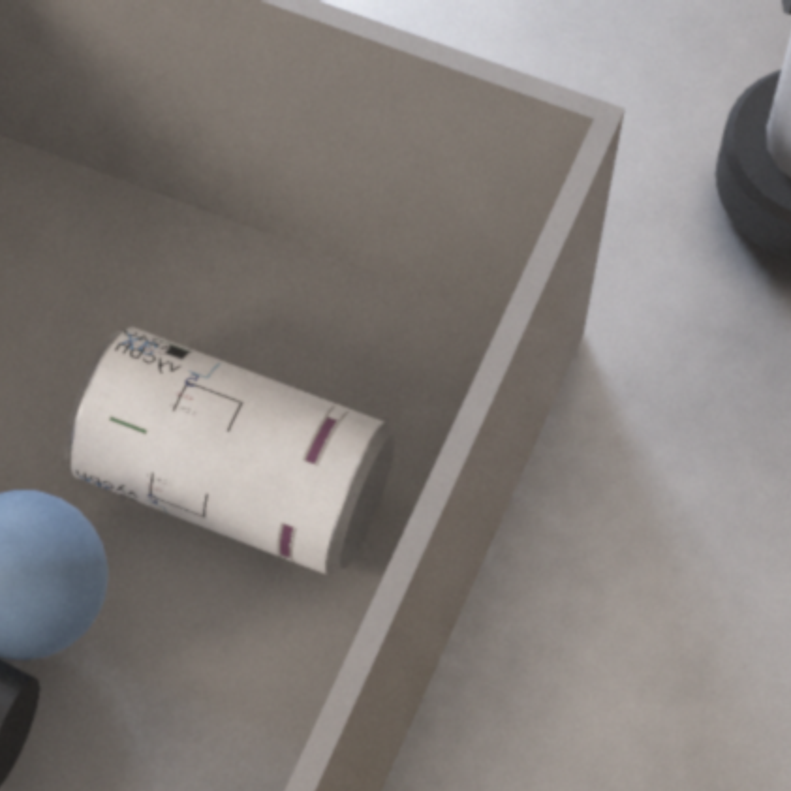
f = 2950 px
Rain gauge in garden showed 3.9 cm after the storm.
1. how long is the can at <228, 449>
13 cm
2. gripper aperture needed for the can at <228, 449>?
6.4 cm
